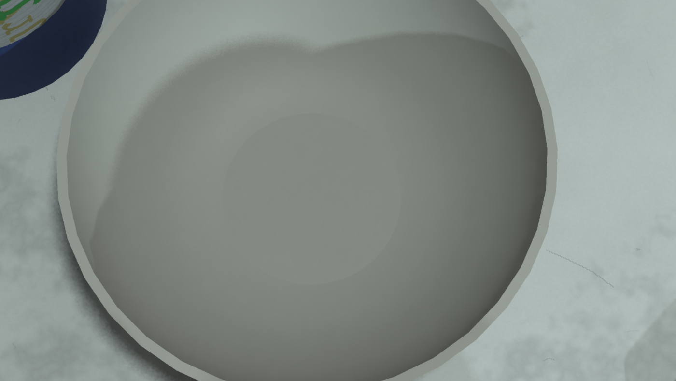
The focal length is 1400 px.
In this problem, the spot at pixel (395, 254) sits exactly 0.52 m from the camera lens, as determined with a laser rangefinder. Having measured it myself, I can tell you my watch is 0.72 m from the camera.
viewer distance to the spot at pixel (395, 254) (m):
0.52
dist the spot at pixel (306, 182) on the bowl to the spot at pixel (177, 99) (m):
0.058
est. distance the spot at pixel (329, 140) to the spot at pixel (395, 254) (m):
0.051
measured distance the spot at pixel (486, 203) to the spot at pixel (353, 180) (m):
0.053
